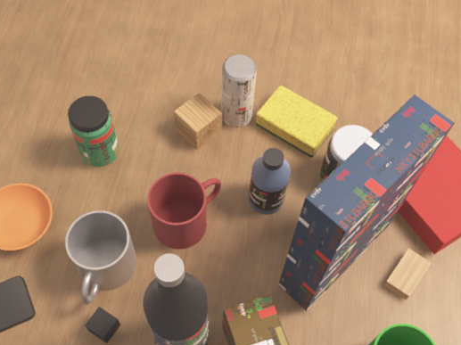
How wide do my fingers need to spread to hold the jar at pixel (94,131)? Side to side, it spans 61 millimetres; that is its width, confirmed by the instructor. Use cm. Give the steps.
Physical span ≈ 6.1 cm (as stated)
So the width is 6.1 cm.
